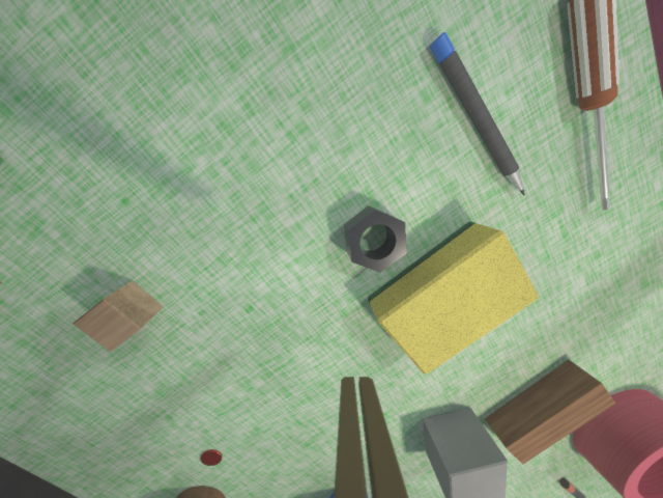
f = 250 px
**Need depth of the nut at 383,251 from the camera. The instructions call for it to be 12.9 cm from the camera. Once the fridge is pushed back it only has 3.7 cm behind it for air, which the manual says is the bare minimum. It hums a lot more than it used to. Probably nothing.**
Approximately 17.8 cm.

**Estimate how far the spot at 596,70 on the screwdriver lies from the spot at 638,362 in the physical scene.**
Just about 29.4 cm.

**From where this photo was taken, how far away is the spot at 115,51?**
Somewhere near 13.7 cm.

